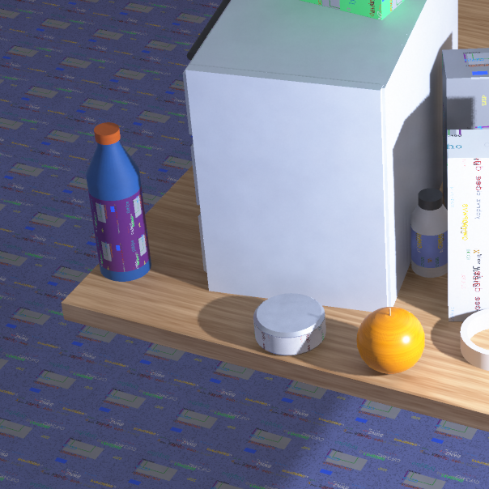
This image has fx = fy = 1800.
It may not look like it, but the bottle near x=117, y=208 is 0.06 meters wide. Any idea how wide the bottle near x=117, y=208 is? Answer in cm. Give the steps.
True span = 6.0 cm (given)
There's nothing to calculate: the width is 6.0 cm.
